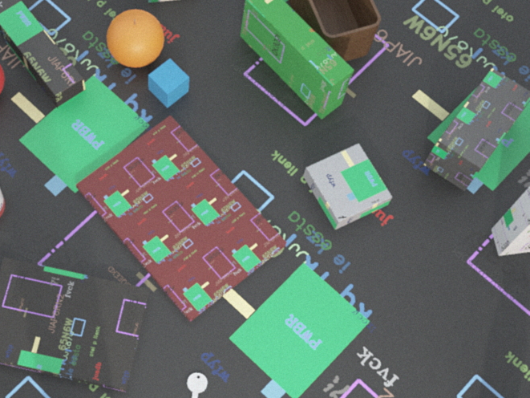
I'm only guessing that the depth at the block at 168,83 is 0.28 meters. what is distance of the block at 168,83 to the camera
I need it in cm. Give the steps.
Actual size ≈ 4.8 cm
Edge pixels: (155, 95), (181, 70)
Apparent size = √((181 − 155)² + (95 − 70)²) = 36 px
Focal length ≈ 990 px
Depth = focal length × actual size / apparent size = 990 × 4.8 / 36 = 132.0 cm
